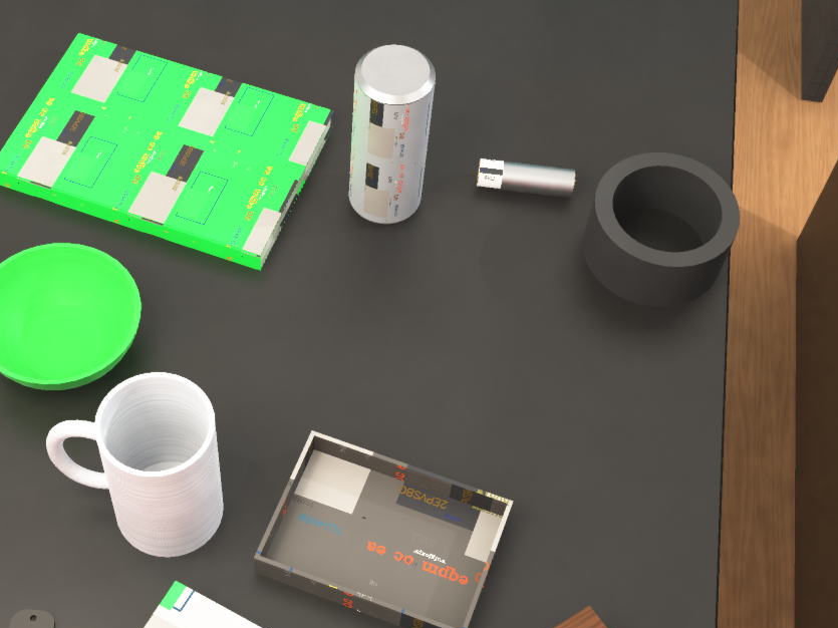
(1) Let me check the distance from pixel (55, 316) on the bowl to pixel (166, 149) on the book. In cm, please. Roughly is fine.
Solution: approx. 16 centimeters
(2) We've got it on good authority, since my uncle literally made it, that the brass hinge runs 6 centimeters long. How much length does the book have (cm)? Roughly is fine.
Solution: approx. 22 centimeters
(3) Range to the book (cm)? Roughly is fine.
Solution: approx. 104 centimeters
